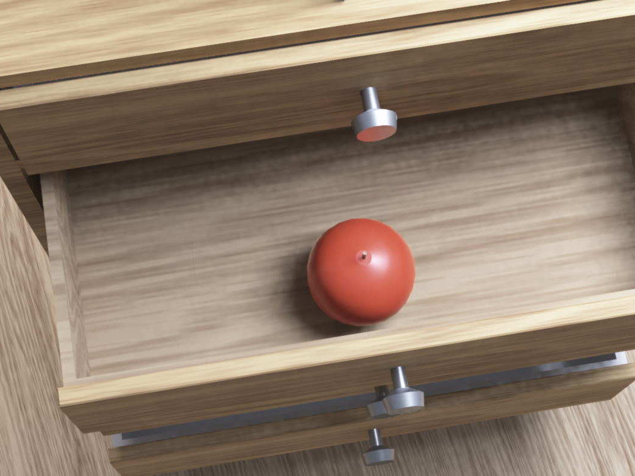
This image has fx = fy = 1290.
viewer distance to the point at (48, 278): 51.2 inches
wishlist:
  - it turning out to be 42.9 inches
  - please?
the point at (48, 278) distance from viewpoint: 51.2 inches
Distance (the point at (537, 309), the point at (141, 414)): 10.5 inches
